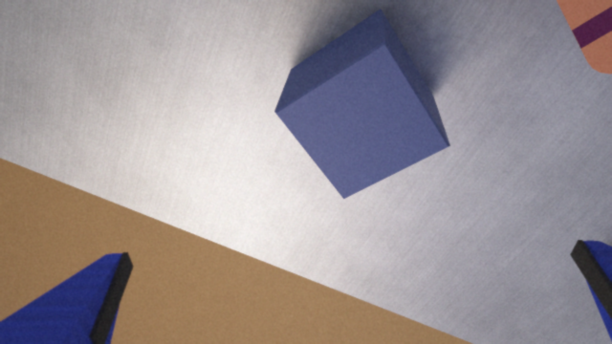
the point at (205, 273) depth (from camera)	1400 mm
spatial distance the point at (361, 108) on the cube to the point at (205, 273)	1357 mm
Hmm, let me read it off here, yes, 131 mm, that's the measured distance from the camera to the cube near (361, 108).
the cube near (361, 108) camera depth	131 mm
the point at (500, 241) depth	201 mm
